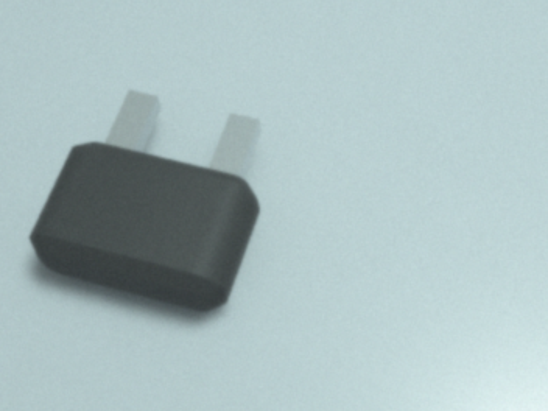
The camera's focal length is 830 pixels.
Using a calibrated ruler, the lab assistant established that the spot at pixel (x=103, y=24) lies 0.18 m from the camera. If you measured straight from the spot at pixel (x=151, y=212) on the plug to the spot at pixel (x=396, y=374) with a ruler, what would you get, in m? 0.049 m
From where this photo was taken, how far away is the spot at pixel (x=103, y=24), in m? The answer is 0.18 m.
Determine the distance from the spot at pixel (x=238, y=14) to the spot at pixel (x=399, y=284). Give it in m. 0.069 m
